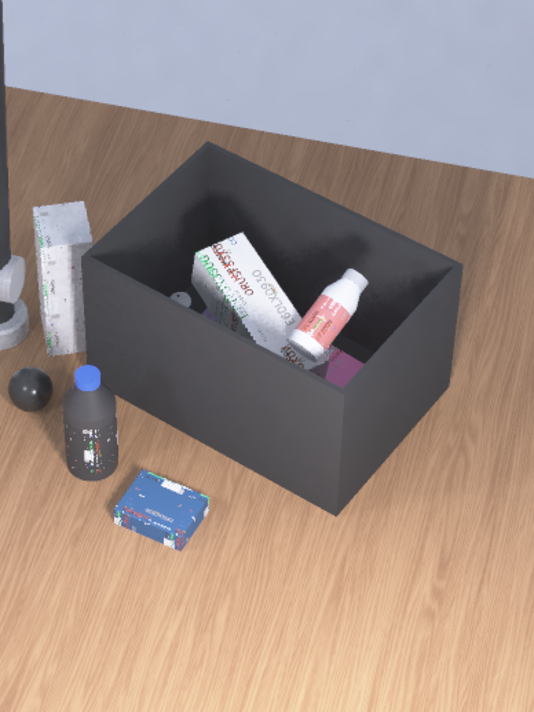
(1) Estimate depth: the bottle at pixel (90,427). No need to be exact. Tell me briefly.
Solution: Close to 2.6 metres.
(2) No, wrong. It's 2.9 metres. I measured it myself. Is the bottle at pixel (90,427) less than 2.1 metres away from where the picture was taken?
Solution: No.
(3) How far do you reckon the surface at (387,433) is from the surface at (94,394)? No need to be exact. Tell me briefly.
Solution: Straight line: 0.4 metres.
